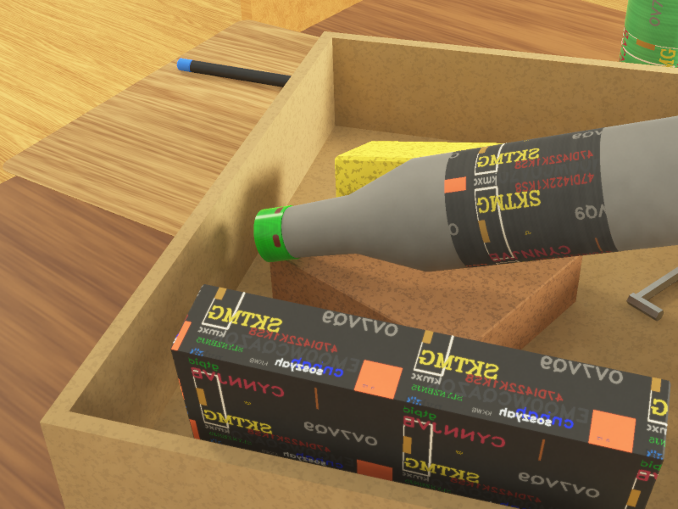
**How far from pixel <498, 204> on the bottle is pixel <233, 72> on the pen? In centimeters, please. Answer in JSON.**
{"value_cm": 40.7}

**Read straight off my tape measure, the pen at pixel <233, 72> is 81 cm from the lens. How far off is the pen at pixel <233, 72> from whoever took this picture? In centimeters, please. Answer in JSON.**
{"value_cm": 81}

